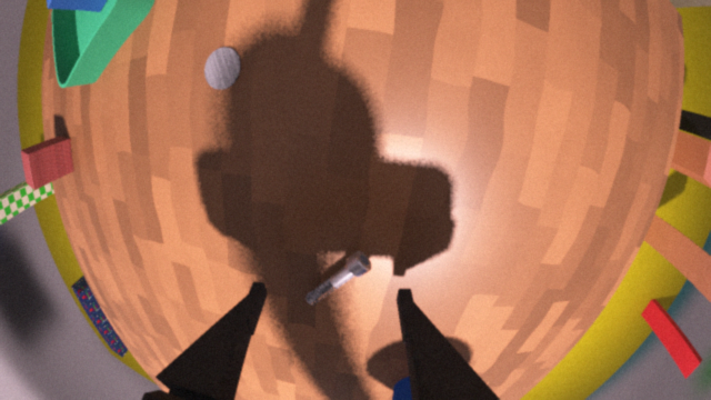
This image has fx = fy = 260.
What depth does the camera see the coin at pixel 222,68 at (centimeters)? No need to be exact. 10 centimeters
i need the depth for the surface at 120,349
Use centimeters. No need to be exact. 137 centimeters
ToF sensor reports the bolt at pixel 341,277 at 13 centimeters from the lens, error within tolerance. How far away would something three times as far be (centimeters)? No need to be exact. 39 centimeters
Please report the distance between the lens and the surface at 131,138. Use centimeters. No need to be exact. 12 centimeters
